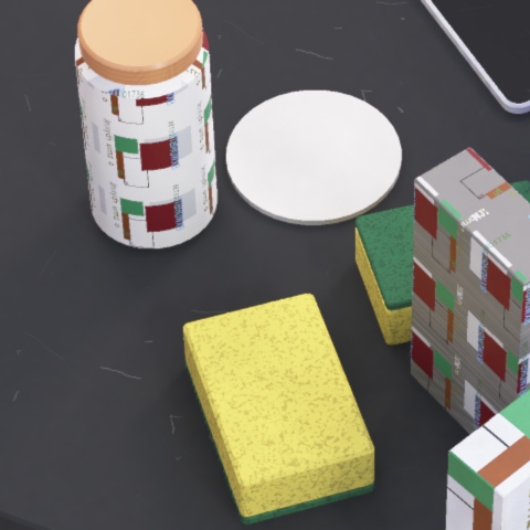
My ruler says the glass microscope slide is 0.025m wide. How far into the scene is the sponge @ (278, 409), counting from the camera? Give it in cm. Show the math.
Physical span ≈ 7.9 cm
Opposite edges: (209, 432), (347, 383)
Span in pixels = √((347 - 209)² + (432 - 383)²) = 146 px
Focal length ≈ 2990 px
Depth = focal length · physical span / span in pixels = 2990 · 7.9 / 146 = 161.8 cm
